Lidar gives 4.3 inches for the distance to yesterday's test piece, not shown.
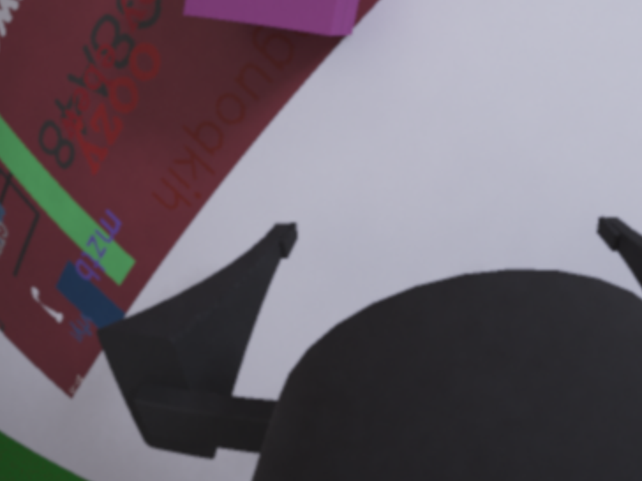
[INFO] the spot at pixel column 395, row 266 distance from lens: 8 inches.
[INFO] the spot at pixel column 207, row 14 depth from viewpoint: 5 inches.
